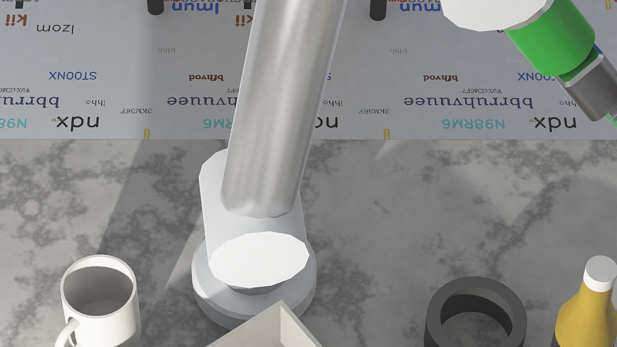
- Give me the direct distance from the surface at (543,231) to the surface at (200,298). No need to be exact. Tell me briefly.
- About 0.4 metres apart.
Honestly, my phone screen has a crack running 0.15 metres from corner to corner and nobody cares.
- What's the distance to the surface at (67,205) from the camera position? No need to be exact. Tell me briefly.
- Close to 2.1 metres.
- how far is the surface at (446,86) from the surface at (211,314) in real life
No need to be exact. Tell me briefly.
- approx 1.2 metres
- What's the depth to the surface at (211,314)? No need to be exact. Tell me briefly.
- It's about 2 metres away.
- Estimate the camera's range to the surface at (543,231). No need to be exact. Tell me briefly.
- Somewhere near 2 metres.
